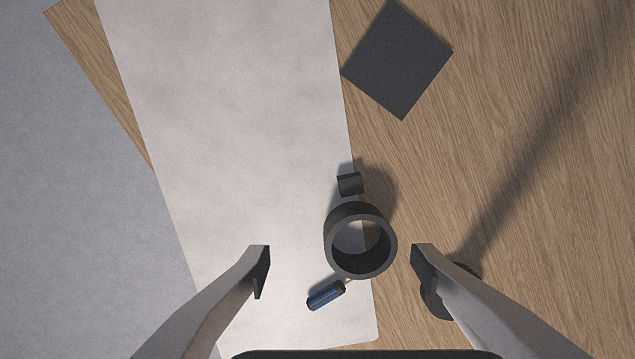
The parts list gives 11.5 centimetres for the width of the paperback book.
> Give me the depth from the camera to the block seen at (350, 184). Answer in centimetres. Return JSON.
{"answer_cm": 31.9}
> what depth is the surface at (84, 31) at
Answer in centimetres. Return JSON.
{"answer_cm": 28.8}
